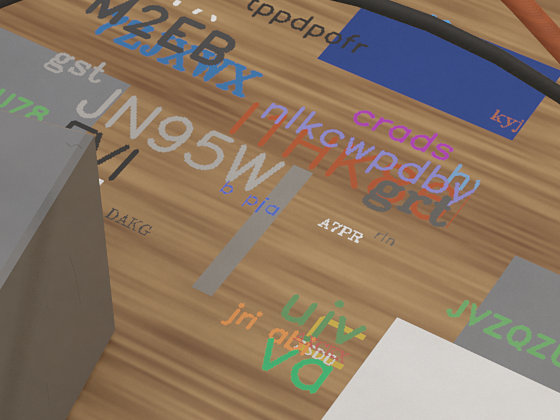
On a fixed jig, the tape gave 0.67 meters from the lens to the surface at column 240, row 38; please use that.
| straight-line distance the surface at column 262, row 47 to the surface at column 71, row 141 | 0.158 meters |
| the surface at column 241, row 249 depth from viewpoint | 0.608 meters |
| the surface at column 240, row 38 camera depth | 0.67 meters |
